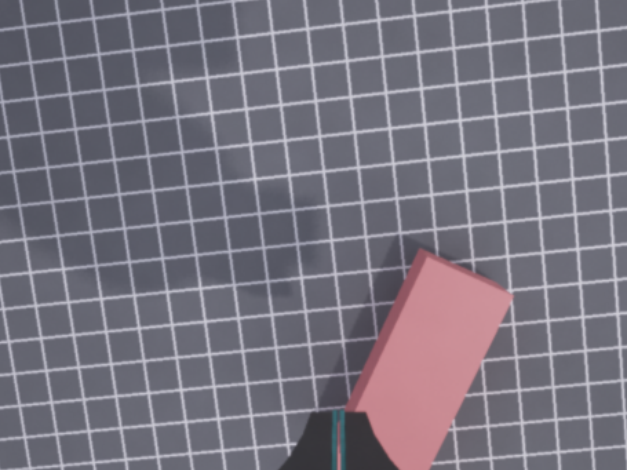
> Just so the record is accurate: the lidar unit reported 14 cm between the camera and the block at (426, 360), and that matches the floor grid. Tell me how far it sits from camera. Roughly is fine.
Measured from the camera, the block at (426, 360) is 14 cm away.
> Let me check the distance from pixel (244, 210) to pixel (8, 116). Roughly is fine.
The distance from pixel (244, 210) to pixel (8, 116) is 7 cm.
